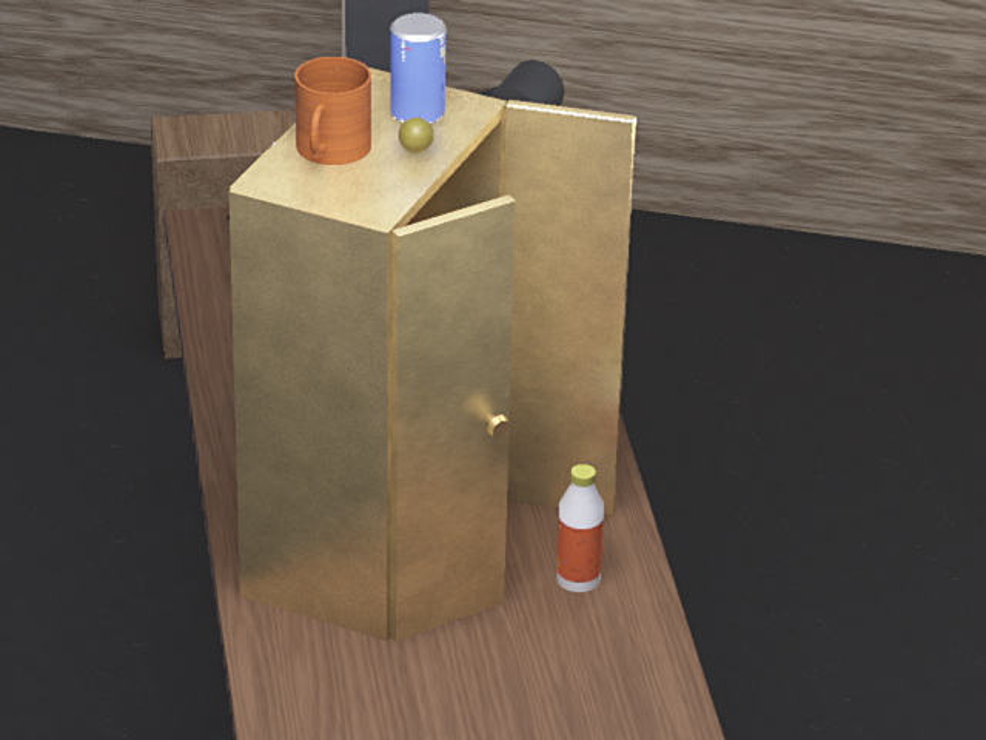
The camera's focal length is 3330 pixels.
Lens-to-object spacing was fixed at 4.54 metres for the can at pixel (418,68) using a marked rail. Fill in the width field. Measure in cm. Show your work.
Distance ≈ 454.0 cm (as stated)
Endpoints: (390, 69), (444, 69)
Apparent size = 444 - 390 = 54 px
True size = distance * apparent size / focal length = 454.0 * 54 / 3330 = 7.4 cm
